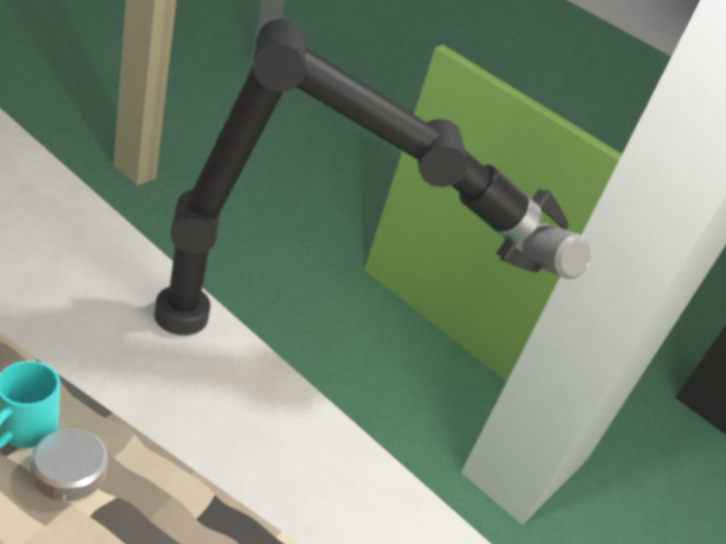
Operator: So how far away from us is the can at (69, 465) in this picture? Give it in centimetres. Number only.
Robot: 102.5
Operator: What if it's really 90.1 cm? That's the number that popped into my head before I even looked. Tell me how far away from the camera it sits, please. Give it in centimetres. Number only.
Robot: 102.5
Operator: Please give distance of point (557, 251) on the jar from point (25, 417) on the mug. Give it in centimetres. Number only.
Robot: 69.6
